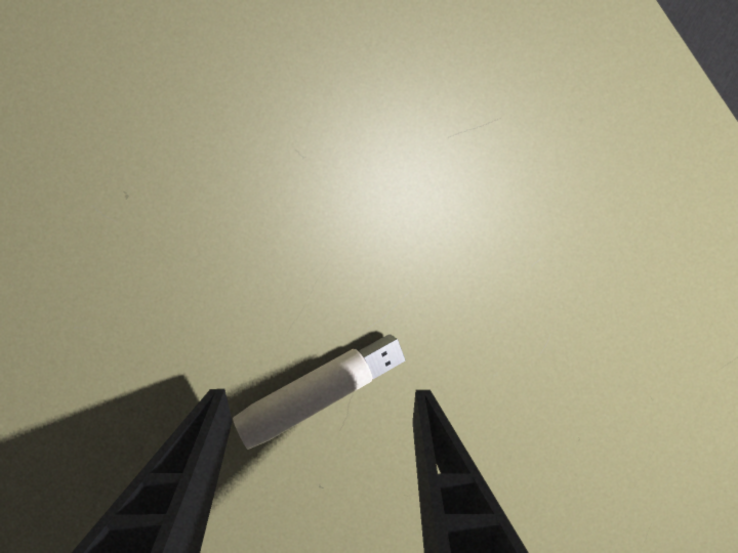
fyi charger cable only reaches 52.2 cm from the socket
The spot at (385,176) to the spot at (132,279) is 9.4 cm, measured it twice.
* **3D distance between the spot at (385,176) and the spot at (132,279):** 9.4 cm
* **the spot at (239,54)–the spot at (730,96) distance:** 200.6 cm
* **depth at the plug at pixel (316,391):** 17.1 cm
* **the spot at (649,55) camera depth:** 21.7 cm
